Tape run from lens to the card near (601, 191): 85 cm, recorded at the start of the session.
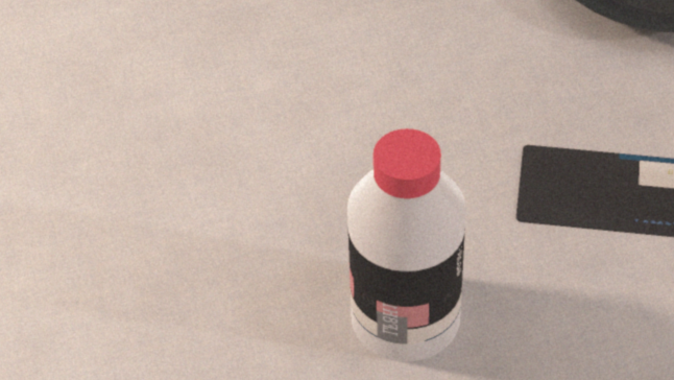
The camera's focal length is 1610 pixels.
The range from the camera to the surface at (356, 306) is 77.5 cm.
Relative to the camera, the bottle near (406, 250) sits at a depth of 71.9 cm.
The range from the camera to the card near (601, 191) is 85 cm.
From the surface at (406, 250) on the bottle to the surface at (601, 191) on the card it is 17.2 cm.
